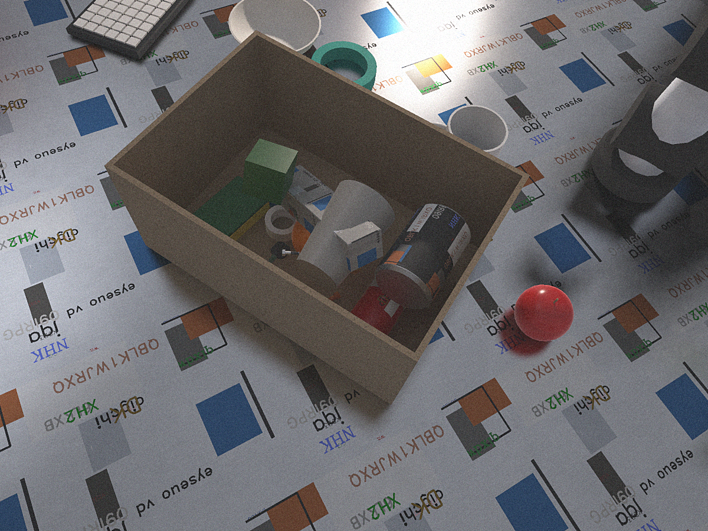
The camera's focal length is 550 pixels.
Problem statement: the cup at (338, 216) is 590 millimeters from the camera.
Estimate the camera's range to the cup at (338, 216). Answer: 590 millimeters
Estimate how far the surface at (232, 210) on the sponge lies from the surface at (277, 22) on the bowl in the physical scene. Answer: around 397 millimeters
